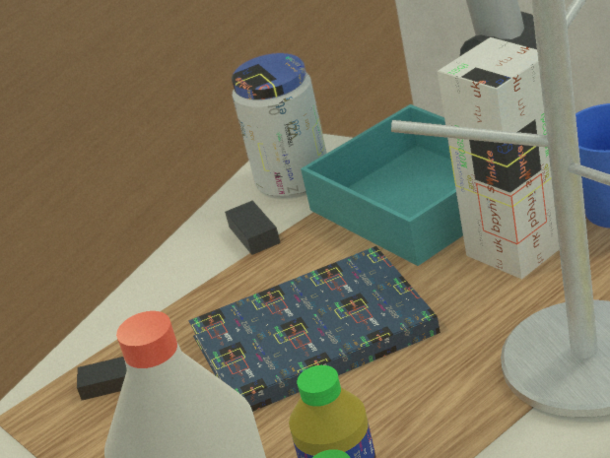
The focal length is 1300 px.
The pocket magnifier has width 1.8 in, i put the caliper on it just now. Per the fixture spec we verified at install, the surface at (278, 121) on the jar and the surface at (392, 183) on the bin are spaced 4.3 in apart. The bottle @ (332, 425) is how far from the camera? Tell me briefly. It's 29.2 in away.
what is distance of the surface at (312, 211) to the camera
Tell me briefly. The camera is 42.1 in from the surface at (312, 211).
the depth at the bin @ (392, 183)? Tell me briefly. Depth: 42.4 in.
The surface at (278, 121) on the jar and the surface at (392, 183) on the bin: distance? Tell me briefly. Based on your figure, 4.3 in.
